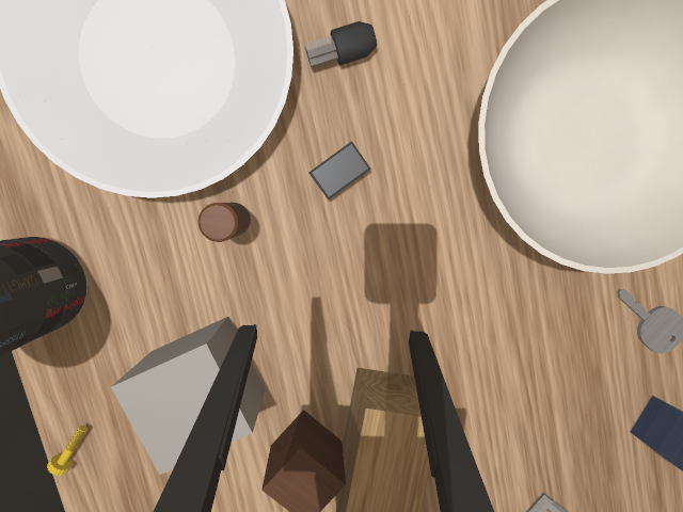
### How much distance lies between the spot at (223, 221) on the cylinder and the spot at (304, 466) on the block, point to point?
13 cm

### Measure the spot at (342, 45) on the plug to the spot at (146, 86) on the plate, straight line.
10.6 cm

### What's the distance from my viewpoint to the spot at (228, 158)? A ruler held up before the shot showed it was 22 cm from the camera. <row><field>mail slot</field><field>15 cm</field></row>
22 cm

